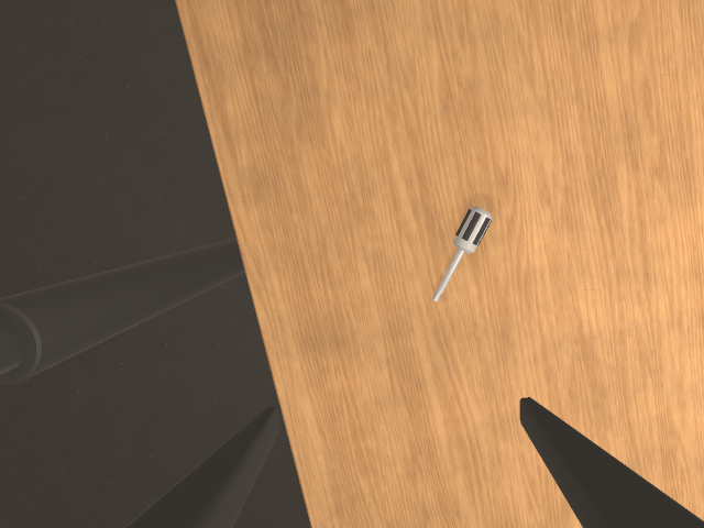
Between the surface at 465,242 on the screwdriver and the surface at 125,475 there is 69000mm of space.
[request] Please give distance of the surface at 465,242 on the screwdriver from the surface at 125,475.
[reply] About 1632mm, going by the photo. Is 69000mm a typo?
